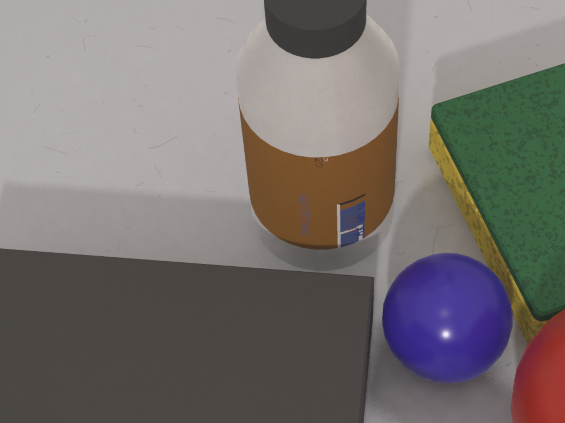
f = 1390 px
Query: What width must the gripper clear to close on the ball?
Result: About 41 mm.
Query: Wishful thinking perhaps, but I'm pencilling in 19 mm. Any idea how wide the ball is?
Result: About 41 mm.
